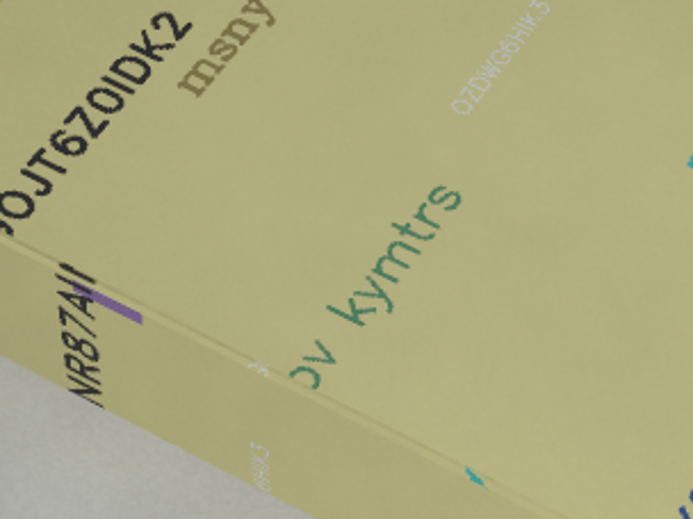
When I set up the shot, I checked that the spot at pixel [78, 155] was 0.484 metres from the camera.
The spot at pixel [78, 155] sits 0.484 metres from the camera.
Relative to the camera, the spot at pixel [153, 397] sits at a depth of 0.483 metres.
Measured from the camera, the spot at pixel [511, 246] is 0.474 metres away.
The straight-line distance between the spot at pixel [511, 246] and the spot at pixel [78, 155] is 0.058 metres.
